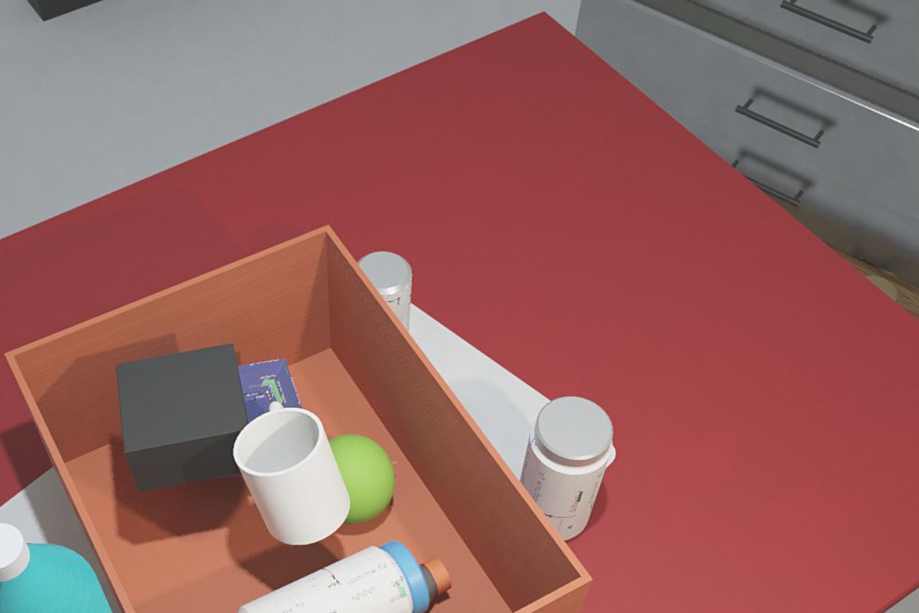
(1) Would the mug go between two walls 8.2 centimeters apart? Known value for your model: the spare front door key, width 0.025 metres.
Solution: yes
